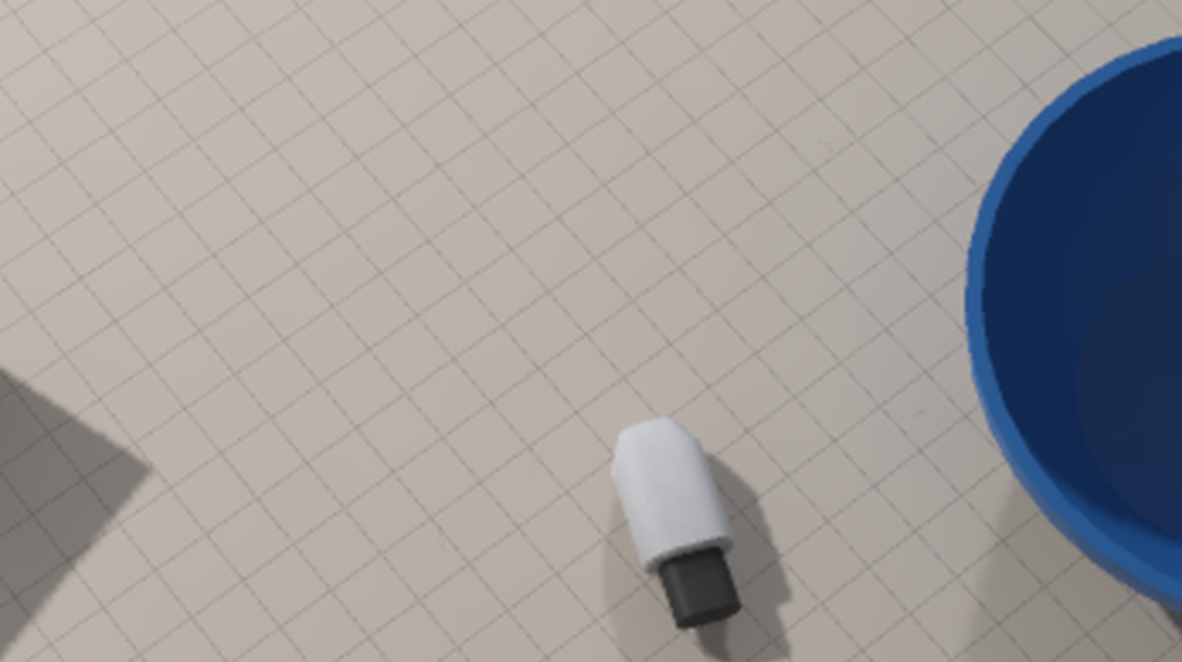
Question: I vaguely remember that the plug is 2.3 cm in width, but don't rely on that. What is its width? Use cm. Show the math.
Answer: Depth ≈ 44.9 cm
Endpoints: (633, 537), (720, 508)
Size in pixels = √((720 − 633)² + (537 − 508)²) = 92 px
Focal length ≈ 2460 px
True size = depth × size in pixels / focal length = 44.9 × 92 / 2460 = 1.7 cm
